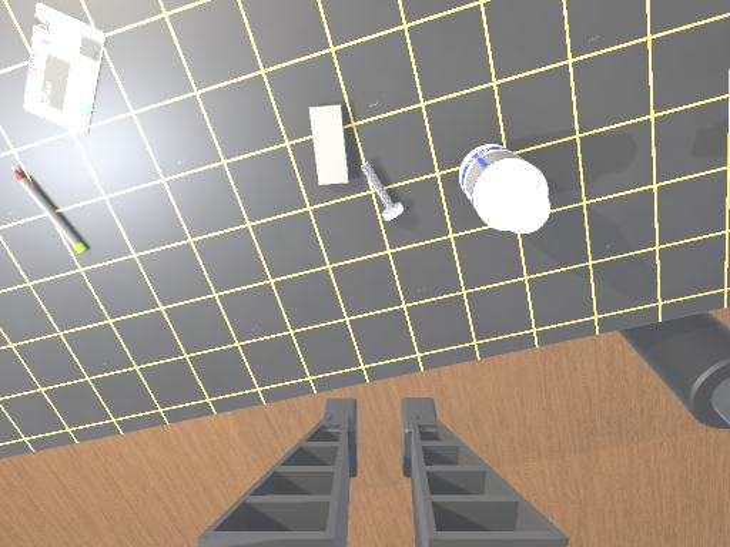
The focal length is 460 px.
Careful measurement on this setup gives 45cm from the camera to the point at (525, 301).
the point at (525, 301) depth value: 45cm
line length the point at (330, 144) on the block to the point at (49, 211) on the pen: 27cm
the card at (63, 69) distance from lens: 38cm
